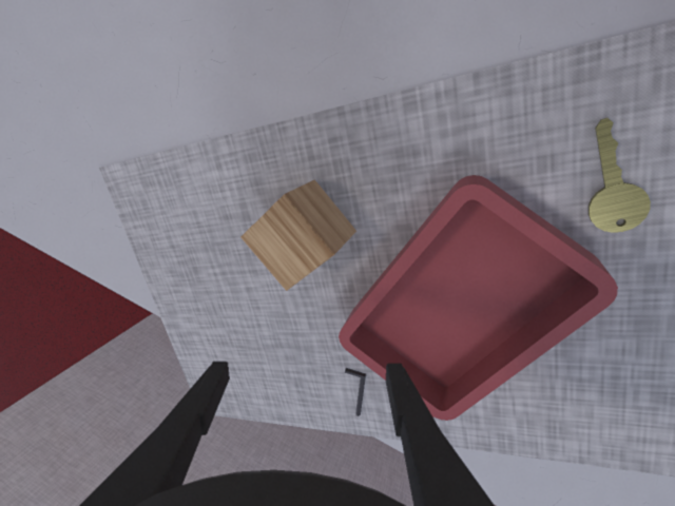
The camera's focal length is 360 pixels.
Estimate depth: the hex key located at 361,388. About 269 millimetres.
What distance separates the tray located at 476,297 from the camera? About 213 millimetres.
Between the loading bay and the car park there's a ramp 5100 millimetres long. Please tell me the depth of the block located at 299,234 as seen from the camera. Close to 193 millimetres.
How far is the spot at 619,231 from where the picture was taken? The spot at 619,231 sits about 175 millimetres away.
